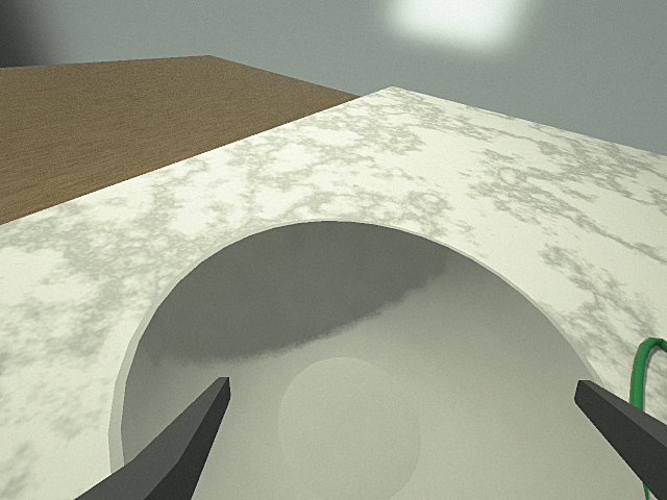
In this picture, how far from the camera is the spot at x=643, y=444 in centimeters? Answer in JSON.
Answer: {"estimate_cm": 7.7}
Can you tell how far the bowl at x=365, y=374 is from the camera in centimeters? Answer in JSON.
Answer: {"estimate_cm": 18.8}
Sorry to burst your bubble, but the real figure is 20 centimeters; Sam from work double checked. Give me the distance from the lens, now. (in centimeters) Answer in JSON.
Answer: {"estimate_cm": 20}
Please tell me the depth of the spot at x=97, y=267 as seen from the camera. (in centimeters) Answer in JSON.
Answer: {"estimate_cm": 24.3}
